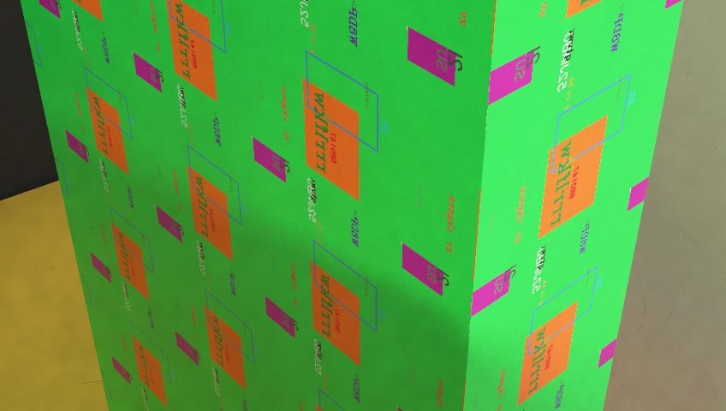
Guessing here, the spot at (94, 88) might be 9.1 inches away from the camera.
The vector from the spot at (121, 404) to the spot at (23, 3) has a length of 6.7 inches.
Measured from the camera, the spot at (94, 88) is 12.9 inches away.
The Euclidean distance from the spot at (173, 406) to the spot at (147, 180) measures 4.1 inches.
